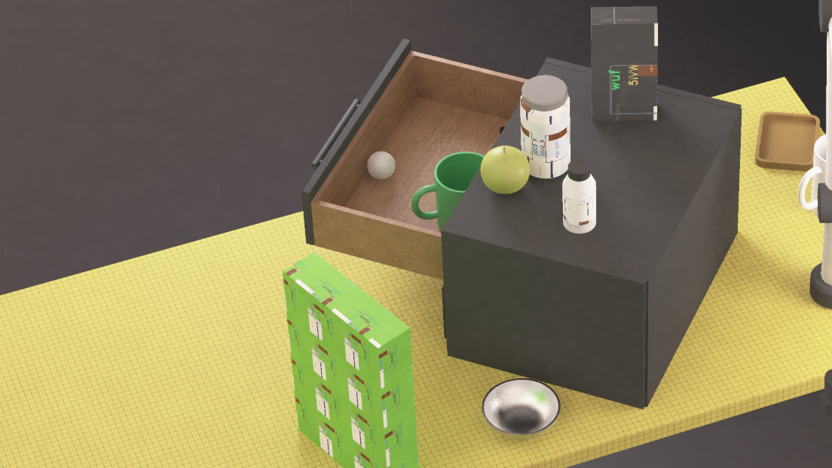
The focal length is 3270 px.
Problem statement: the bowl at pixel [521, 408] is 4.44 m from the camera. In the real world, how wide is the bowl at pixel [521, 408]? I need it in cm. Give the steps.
Depth ≈ 444.0 cm (as stated)
Opposite edges: (481, 408), (559, 408)
Size in pixels = 559 - 481 = 78 px
True size = depth * size in pixels / focal length = 444.0 * 78 / 3270 = 10.6 cm
